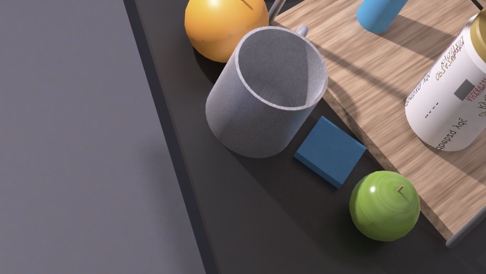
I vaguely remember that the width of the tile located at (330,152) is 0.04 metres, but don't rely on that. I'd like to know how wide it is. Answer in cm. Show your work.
Depth ≈ 124.3 cm
Edge pixels: (307, 136), (352, 168)
Apparent size = √((352 − 307)² + (168 − 136)²) = 55 px
Focal length ≈ 1320 px
True size = depth × apparent size / focal length = 124.3 × 55 / 1320 = 5.2 cm
